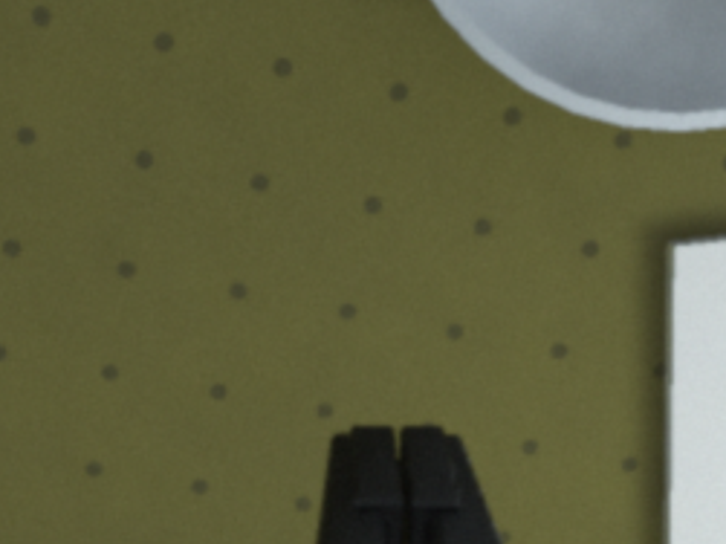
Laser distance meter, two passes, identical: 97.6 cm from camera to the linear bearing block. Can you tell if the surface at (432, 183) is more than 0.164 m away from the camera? Yes
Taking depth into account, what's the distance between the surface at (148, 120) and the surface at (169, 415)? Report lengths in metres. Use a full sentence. The direct distance between the surface at (148, 120) and the surface at (169, 415) works out to 0.066 m.
